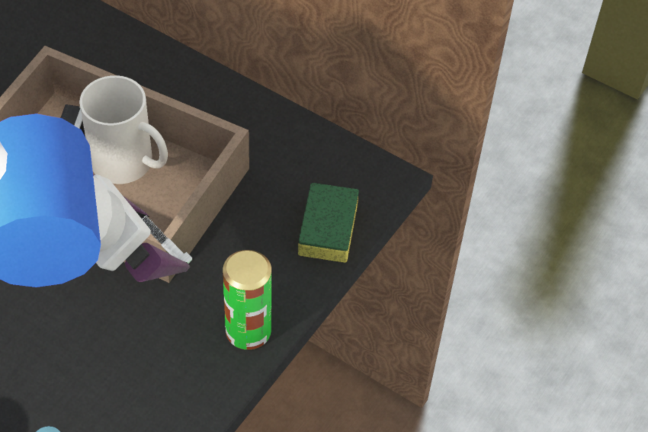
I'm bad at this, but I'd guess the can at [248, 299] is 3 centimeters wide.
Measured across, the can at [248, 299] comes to 5 centimeters.
